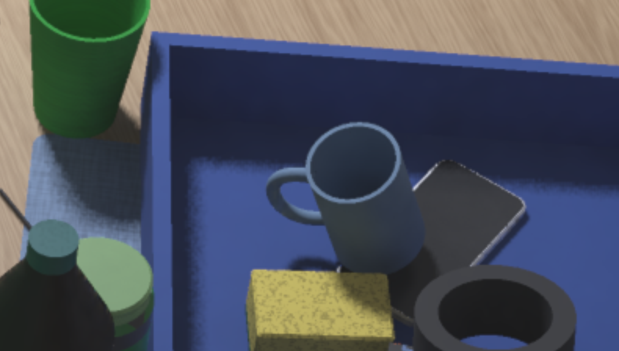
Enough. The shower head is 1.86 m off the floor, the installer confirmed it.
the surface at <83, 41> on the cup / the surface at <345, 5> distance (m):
0.29
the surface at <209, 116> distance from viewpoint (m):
2.83
